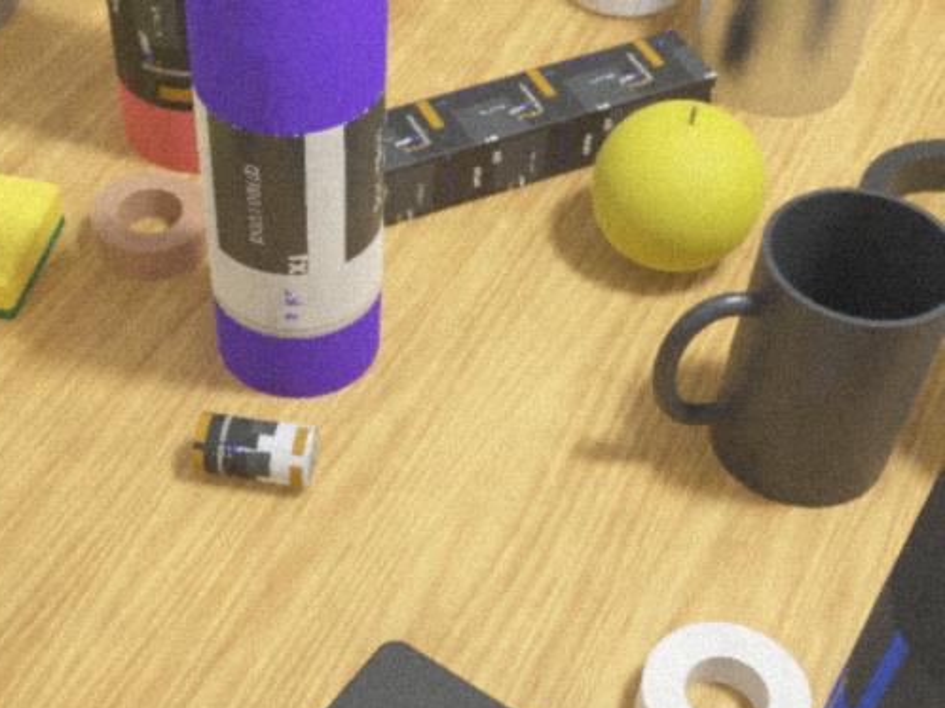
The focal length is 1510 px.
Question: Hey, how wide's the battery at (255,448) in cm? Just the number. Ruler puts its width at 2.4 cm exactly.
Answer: 2.4

